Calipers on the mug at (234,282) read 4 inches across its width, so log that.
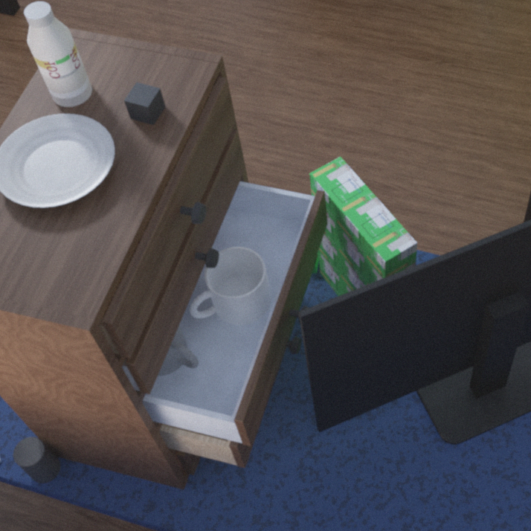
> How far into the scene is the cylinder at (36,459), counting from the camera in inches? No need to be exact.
The distance between the lens and the cylinder at (36,459) is 55 inches.
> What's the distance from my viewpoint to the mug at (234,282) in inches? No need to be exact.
The distance from the camera to the mug at (234,282) is 54 inches.
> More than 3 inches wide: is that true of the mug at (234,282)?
Yep
